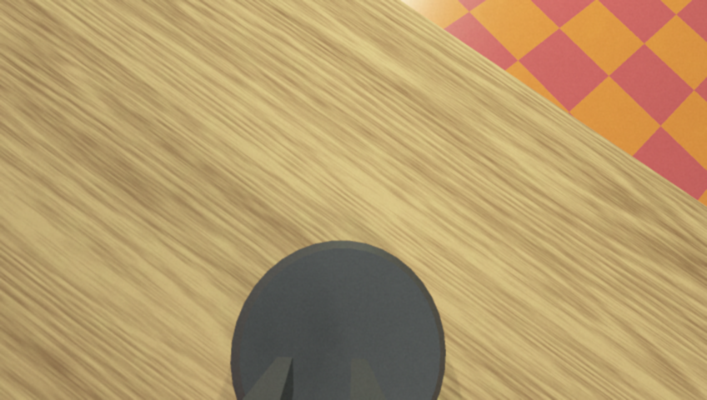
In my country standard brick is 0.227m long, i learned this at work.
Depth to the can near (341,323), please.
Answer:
0.136m
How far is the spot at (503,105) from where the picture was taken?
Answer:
0.219m
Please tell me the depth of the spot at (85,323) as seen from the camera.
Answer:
0.155m
